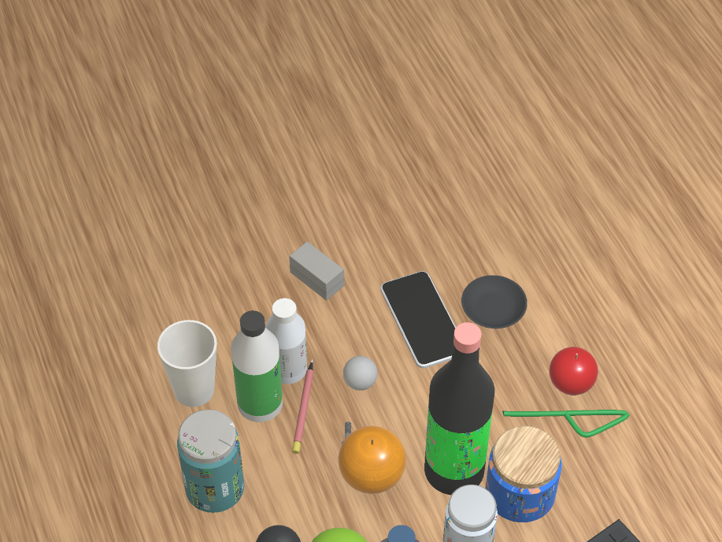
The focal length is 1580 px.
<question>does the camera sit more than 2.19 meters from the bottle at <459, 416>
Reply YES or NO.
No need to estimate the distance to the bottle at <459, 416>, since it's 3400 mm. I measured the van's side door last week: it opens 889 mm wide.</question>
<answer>YES</answer>
